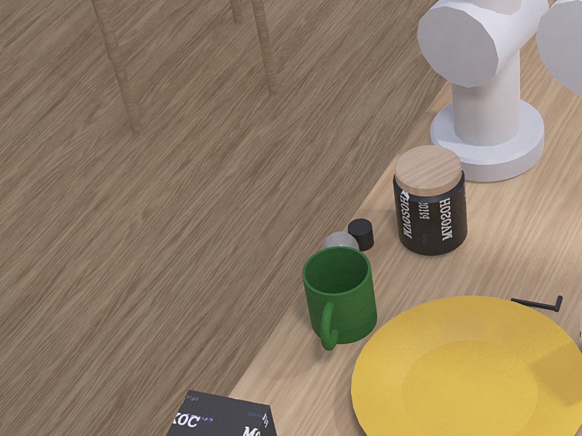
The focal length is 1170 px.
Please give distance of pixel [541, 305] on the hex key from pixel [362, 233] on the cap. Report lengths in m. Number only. 0.22
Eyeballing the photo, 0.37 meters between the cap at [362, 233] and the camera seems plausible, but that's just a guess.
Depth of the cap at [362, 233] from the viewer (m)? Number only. 1.34
